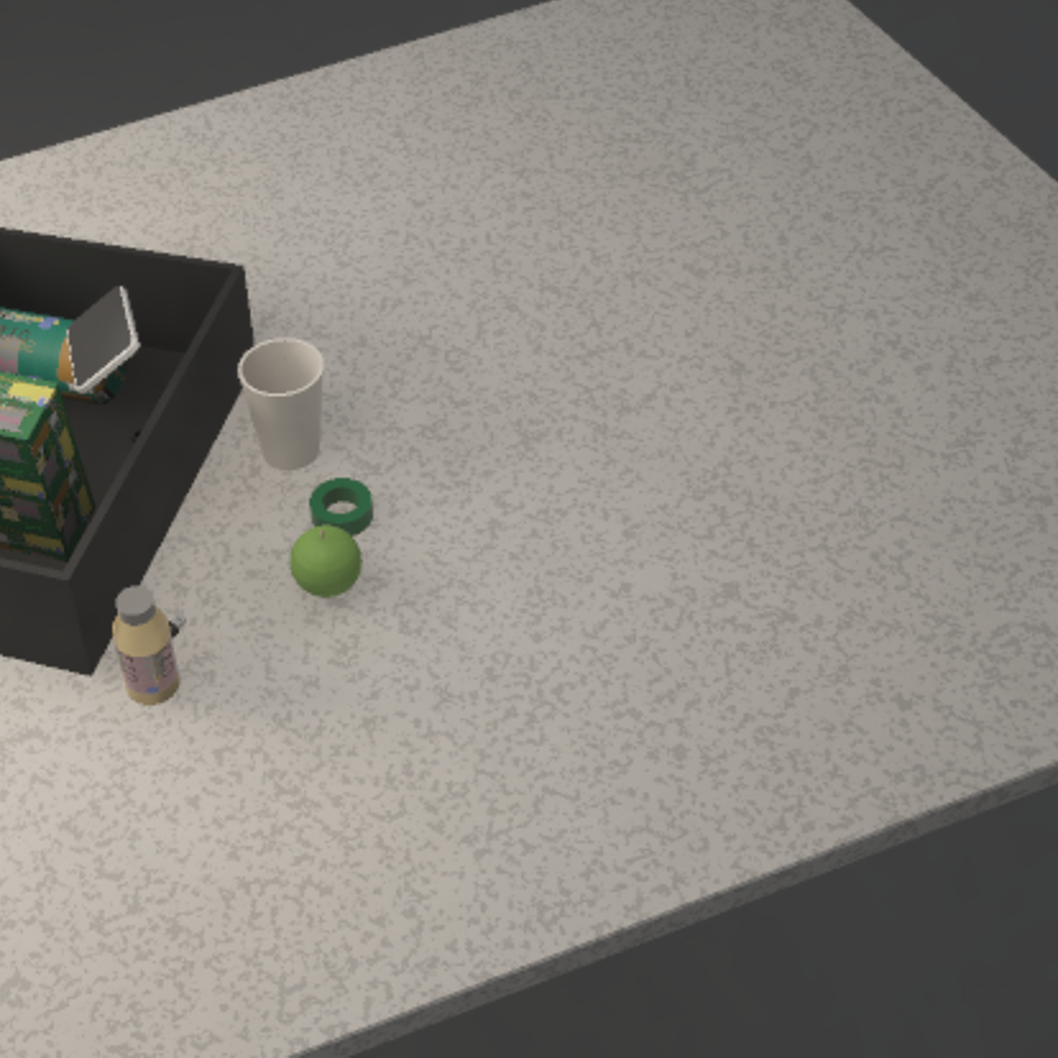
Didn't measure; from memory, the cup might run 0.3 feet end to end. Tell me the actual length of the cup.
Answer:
0.4 feet
